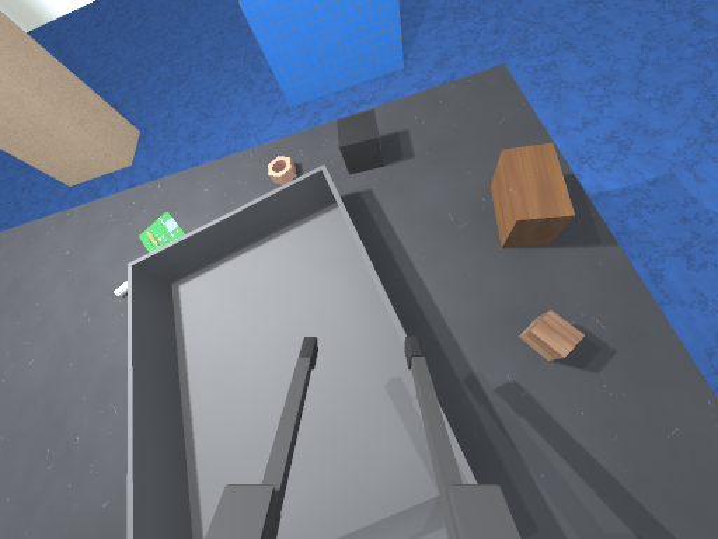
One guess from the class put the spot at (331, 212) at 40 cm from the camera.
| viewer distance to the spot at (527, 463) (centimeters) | 20.3 |
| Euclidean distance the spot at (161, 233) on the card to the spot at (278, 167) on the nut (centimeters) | 19.3 |
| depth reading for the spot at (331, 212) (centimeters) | 32.8 |
